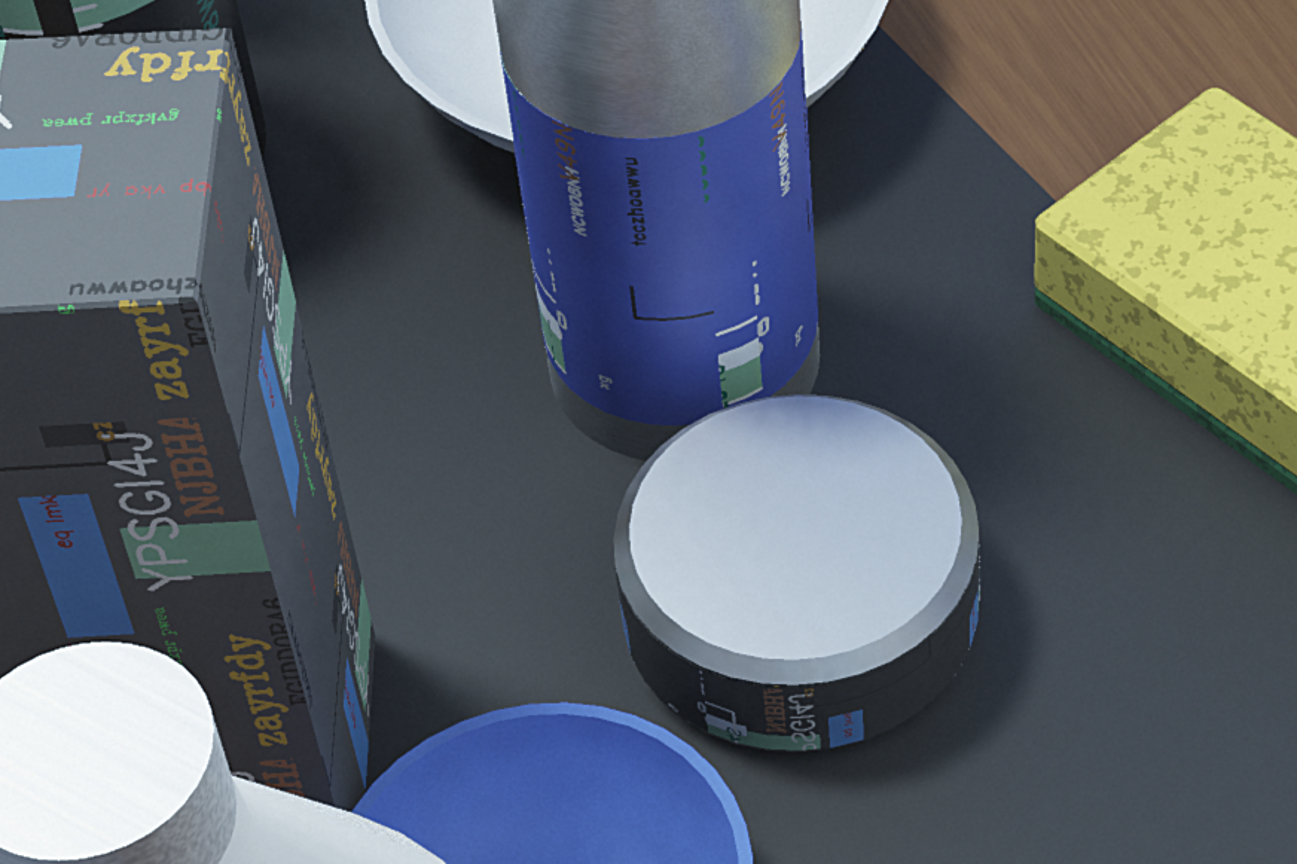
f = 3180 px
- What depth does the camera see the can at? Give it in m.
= 0.727
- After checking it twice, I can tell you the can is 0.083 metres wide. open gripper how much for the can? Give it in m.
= 0.083
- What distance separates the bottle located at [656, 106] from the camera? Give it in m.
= 0.702
